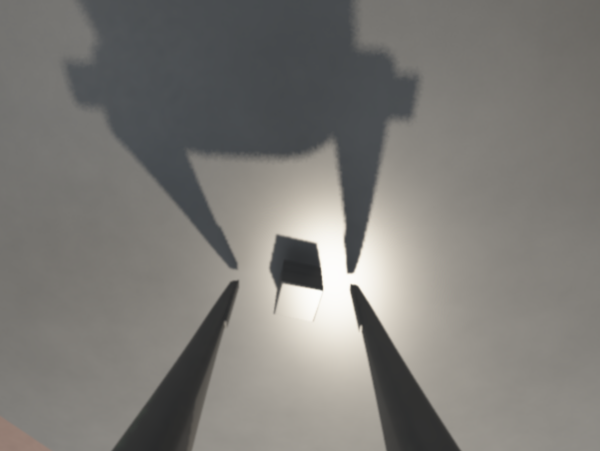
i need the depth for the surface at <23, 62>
14.1 centimetres
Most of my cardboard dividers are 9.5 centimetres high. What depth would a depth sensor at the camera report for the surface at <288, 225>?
17.7 centimetres
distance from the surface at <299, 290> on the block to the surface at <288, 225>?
3.8 centimetres
